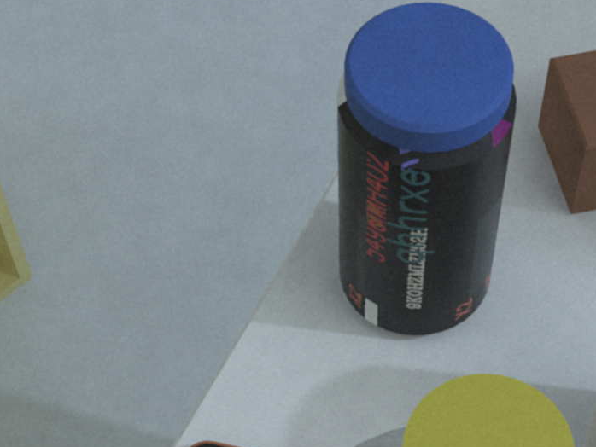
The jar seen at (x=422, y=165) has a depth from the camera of 51 centimetres.
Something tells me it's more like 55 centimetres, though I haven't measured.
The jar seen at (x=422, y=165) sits 51 centimetres from the camera.
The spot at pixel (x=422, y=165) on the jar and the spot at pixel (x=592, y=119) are 13 centimetres apart.
